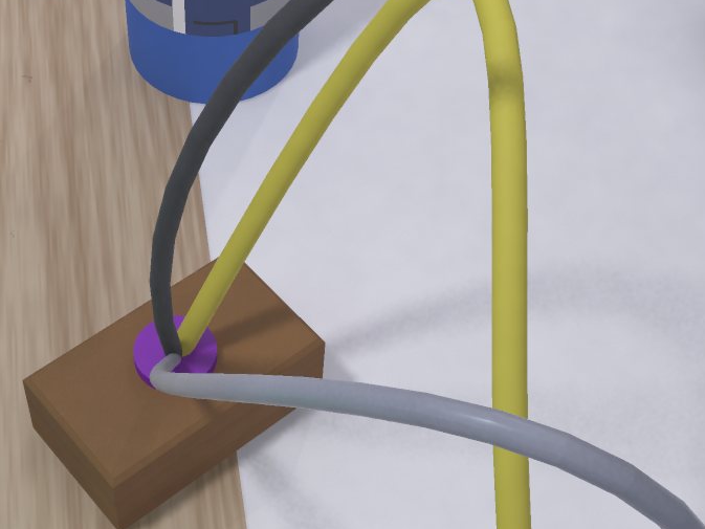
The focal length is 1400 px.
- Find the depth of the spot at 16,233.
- Approximately 21.7 inches.
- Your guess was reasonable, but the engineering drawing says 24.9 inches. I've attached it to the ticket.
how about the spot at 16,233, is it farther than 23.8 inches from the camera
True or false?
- true
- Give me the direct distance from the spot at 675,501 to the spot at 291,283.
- Straight line: 16.7 inches.
